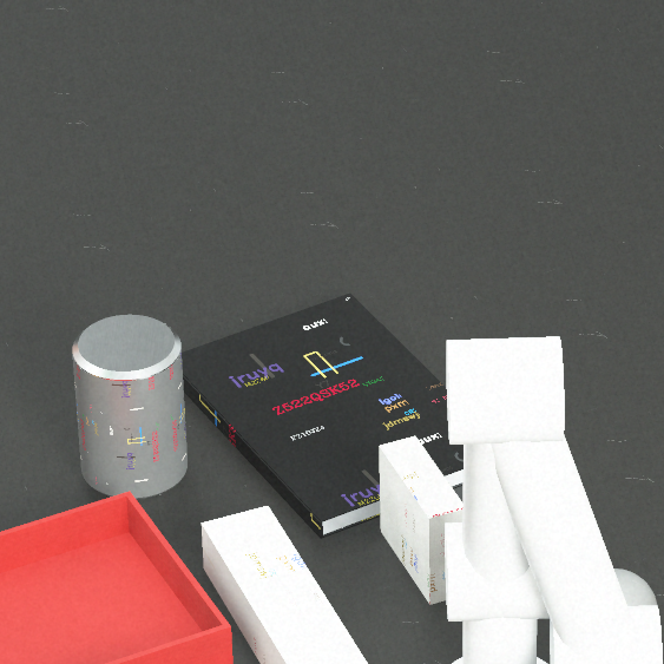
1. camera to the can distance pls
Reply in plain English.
The depth of the can is 2.87m.
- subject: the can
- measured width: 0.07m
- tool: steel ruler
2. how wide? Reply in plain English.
Width-wise, the can comes in at 0.07m.
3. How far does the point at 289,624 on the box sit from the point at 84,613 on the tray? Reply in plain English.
Measured in 3D, the distance from the point at 84,613 on the tray to the point at 289,624 on the box is 0.15m.
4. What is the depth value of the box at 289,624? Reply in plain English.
In camera coordinates, the box at 289,624 has a depth of 2.64m.
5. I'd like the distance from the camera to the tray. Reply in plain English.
The range from the camera to the tray is 2.71m.
